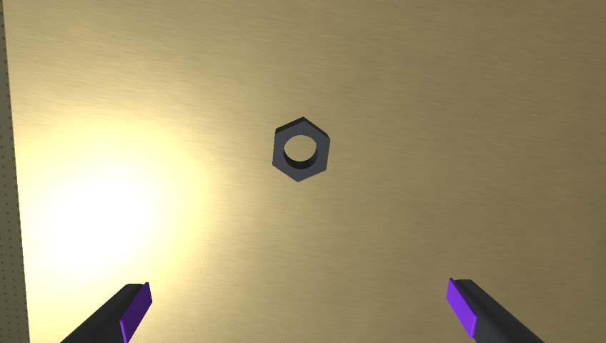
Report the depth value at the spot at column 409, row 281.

29.5 cm

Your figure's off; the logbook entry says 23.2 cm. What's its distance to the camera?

23.2 cm

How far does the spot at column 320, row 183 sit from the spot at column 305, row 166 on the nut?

2.1 cm

